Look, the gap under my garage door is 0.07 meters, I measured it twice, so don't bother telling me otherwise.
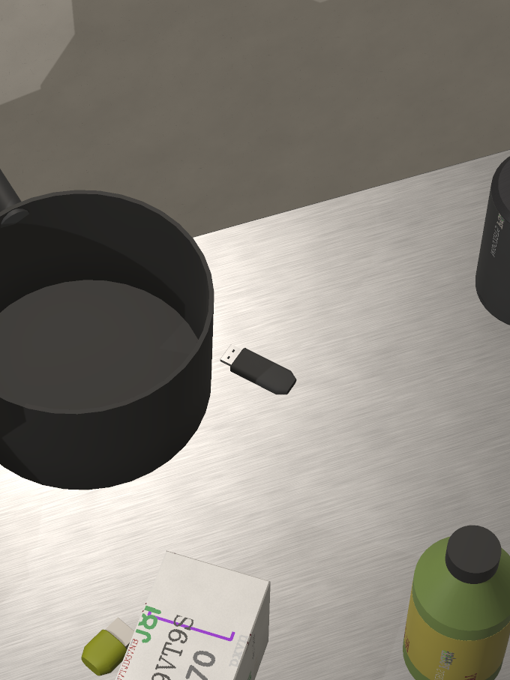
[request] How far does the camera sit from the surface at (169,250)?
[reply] 1.31 meters
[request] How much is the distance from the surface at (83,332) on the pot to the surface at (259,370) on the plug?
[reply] 0.12 meters
